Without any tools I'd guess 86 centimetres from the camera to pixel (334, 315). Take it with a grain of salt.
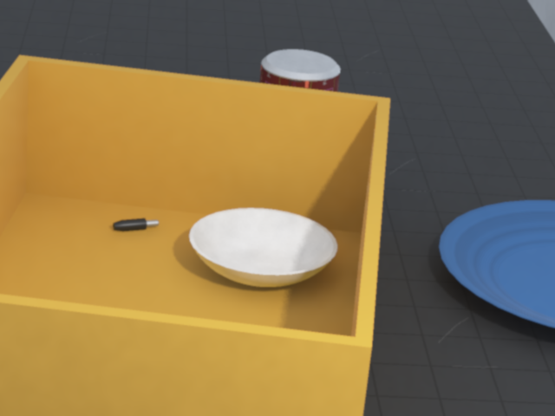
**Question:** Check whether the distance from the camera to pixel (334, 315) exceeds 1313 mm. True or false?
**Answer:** false

